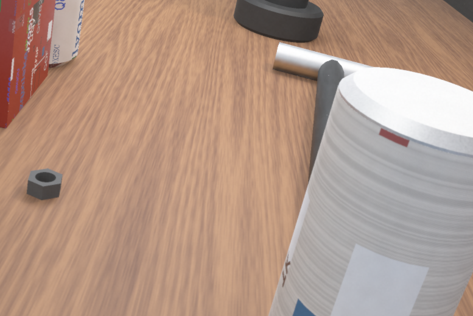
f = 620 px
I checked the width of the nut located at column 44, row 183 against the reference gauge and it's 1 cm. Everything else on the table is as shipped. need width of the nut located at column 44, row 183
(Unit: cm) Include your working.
True size = 1.0 cm (from the question)
Answer: 1.0 cm
